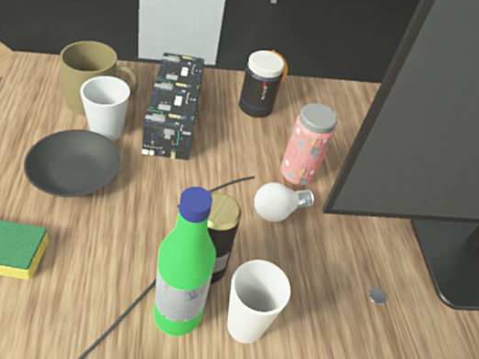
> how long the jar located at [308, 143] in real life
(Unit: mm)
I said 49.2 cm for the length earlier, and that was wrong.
137
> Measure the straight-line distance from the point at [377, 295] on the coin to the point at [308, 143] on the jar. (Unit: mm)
236
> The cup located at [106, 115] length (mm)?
91
